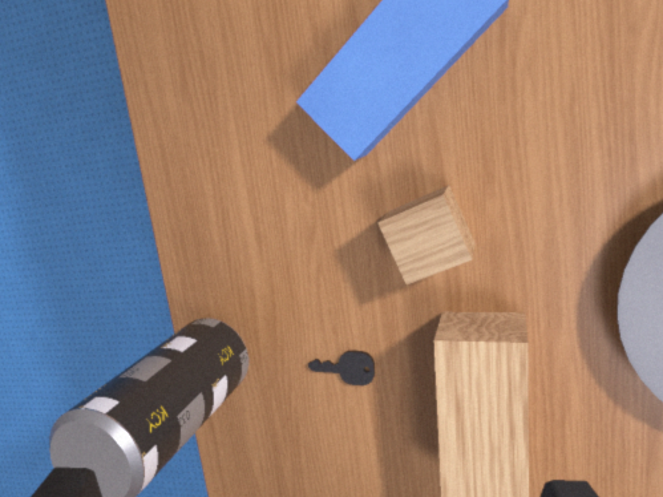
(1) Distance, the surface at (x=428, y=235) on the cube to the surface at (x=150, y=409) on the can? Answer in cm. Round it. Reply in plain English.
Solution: In the real scene, the surface at (x=428, y=235) on the cube and the surface at (x=150, y=409) on the can are separated by 16 centimeters, point to point.
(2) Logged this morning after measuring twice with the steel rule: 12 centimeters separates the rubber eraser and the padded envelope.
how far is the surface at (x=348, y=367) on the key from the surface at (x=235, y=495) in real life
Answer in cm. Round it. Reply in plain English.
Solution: A string stretched from the surface at (x=348, y=367) on the key to the surface at (x=235, y=495) would measure 14 centimeters.
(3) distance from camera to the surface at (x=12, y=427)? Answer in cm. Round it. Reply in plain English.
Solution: The surface at (x=12, y=427) sits 166 centimeters from the camera.
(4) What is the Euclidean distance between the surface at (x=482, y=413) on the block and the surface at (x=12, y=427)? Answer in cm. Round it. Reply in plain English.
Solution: The direct distance between the surface at (x=482, y=413) on the block and the surface at (x=12, y=427) works out to 173 centimeters.
